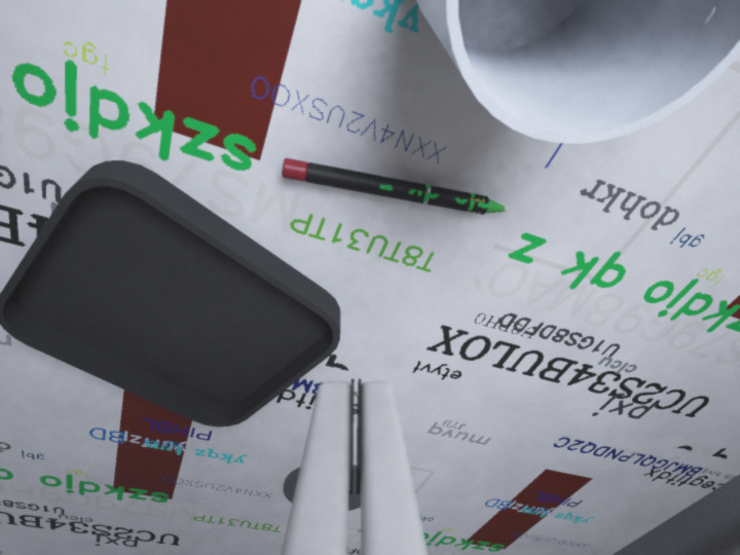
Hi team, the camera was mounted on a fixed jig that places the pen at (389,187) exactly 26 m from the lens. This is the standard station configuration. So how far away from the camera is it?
Roughly 26 centimeters. The 26 m figure must have the wrong number or unit.

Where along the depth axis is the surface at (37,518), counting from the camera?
approx. 49.7 centimeters

